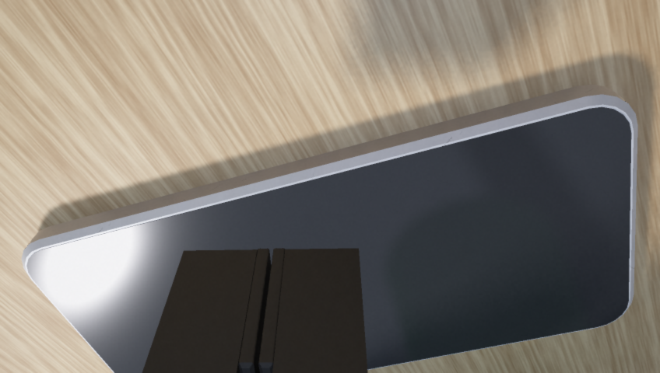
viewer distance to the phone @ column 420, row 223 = 0.117 m
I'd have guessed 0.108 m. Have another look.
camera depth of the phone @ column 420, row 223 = 0.117 m
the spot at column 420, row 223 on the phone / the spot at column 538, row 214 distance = 0.027 m
